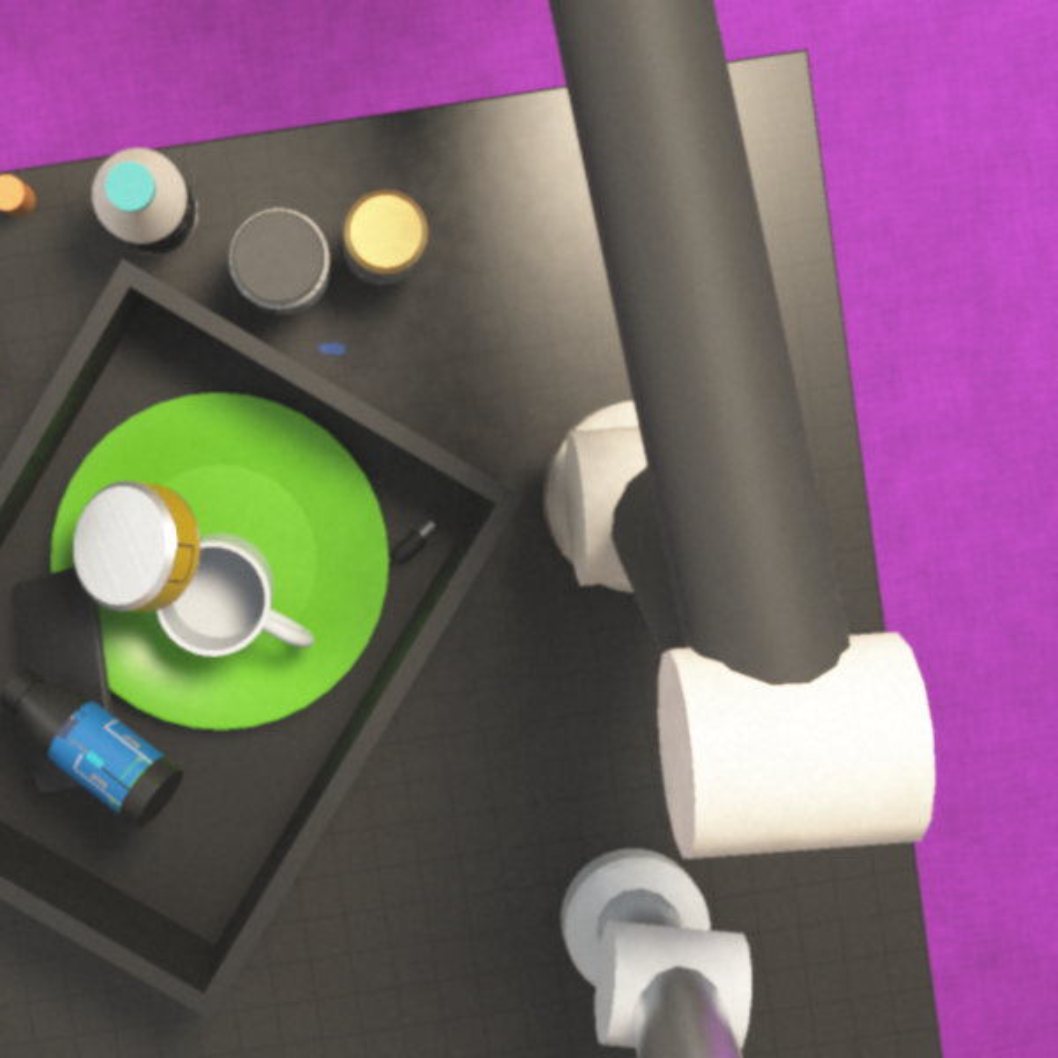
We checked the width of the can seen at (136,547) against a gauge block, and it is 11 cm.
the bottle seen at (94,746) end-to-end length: 17 cm
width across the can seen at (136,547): 11 cm
